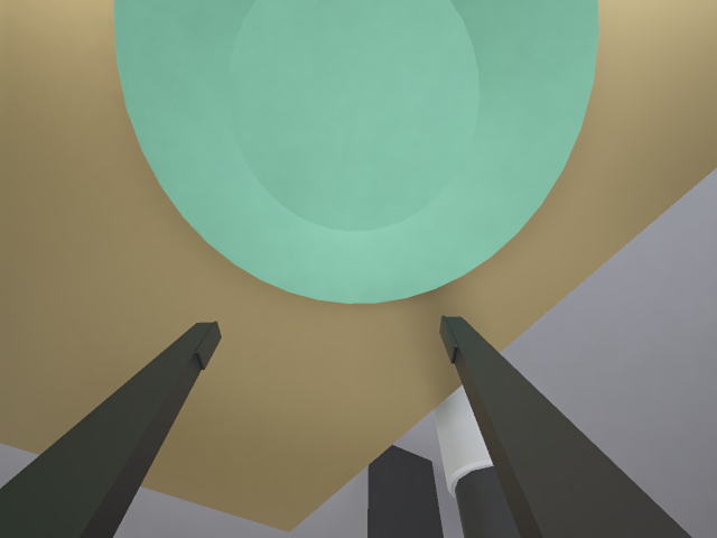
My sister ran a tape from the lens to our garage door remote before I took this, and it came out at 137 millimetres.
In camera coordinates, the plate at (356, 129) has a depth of 178 millimetres.
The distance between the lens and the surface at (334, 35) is 157 millimetres.
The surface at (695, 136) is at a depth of 176 millimetres.
